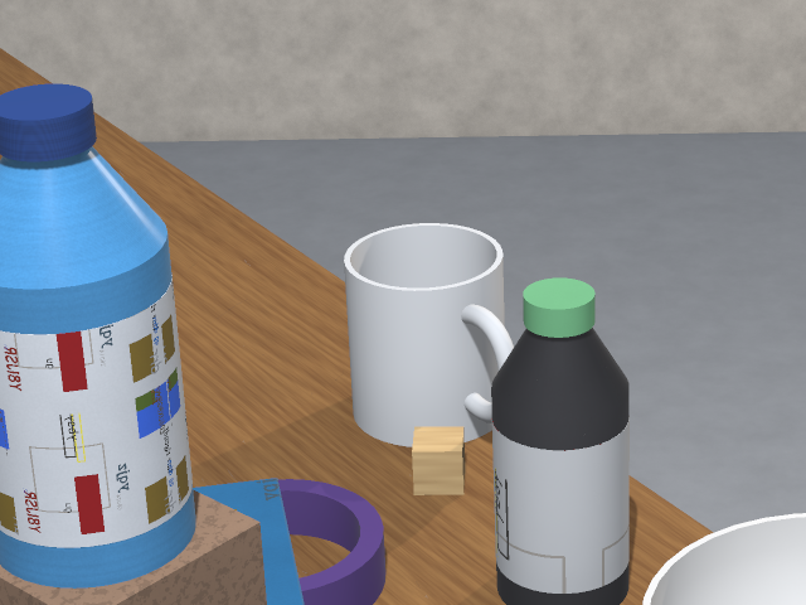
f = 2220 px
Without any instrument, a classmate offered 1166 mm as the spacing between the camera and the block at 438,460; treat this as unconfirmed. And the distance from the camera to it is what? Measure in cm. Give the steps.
Real size ≈ 2.5 cm
Edge pixels: (412, 460), (464, 460)
Apparent size = 464 − 412 = 52 px
Depth = focal length × real size / apparent size = 2220 × 2.5 / 52 = 106.7 cm
